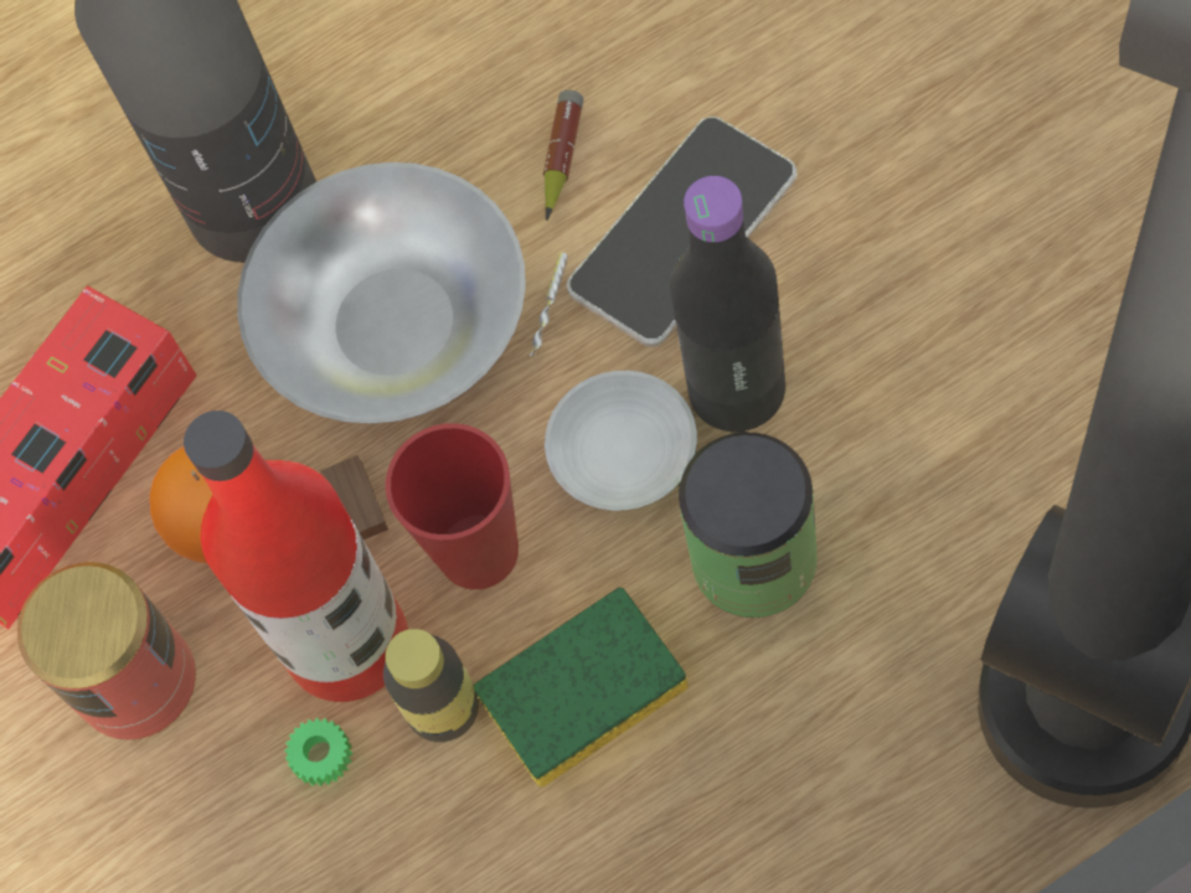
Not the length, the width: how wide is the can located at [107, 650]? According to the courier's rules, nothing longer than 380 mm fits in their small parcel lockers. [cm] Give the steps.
Depth: about 128.0 cm
Edge pixels: (61, 698), (153, 605)
Size in pixels = sqrt((153 - 61)^2 + (698 - 605)^2) = 131 px
Focal length: about 2300 px
Actual size = depth * size in pixels / focal length = 128.0 * 131 / 2300 = 7.3 cm
